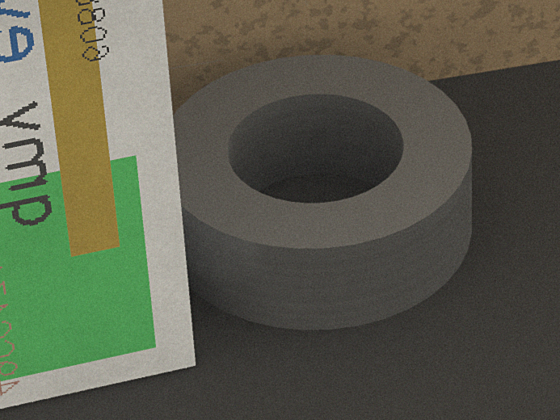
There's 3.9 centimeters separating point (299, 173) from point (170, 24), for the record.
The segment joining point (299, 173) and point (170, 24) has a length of 3.9 centimeters.
